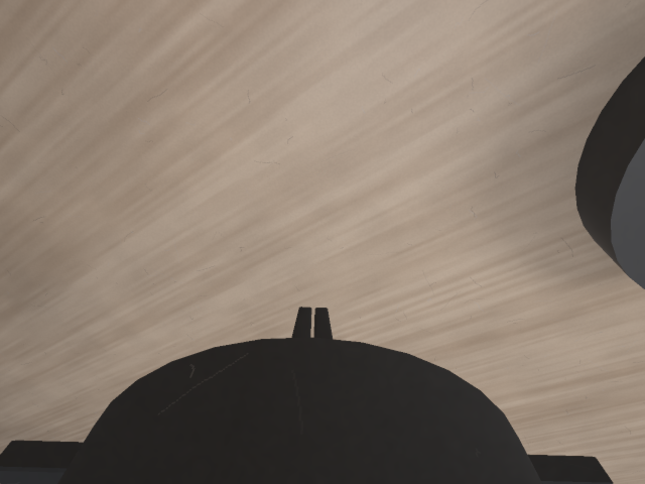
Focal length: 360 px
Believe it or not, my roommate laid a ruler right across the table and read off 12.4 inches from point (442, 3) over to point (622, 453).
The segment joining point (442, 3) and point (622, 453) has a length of 12.4 inches.
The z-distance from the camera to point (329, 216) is 6.2 inches.
